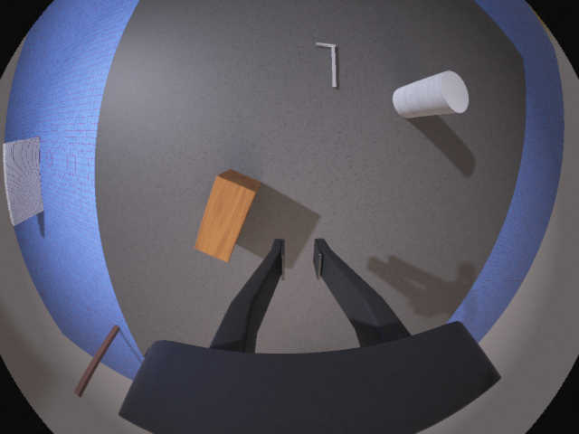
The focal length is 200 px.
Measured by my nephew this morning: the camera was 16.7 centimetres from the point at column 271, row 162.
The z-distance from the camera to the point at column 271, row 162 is 16.7 centimetres.
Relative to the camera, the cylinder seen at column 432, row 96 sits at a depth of 9.7 centimetres.
